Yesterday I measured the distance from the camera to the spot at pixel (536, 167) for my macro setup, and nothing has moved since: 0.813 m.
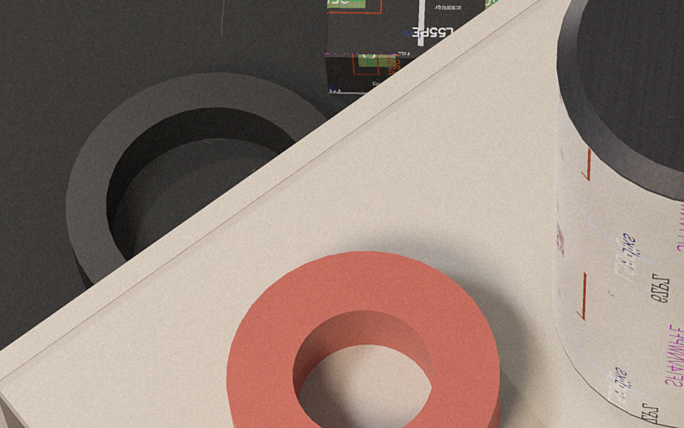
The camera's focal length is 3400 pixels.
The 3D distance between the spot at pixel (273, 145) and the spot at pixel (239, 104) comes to 0.023 m.
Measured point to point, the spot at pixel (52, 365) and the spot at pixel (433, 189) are 0.1 m apart.
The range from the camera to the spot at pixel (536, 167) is 0.813 m.
